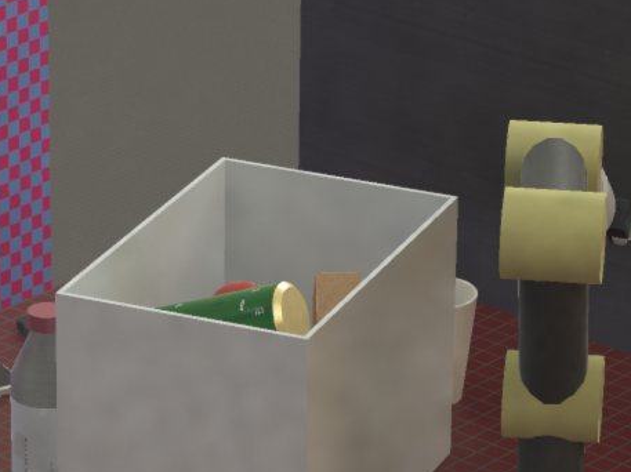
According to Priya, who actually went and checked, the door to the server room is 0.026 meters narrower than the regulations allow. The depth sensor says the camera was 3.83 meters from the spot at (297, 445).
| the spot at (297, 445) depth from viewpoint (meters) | 3.83 |
